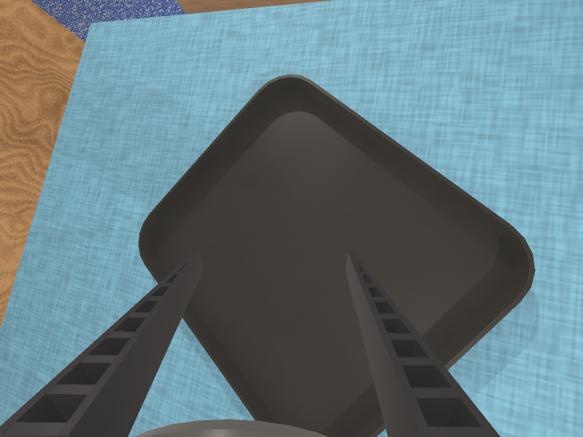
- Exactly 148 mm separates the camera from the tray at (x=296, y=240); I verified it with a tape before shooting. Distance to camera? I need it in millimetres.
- 148 mm.
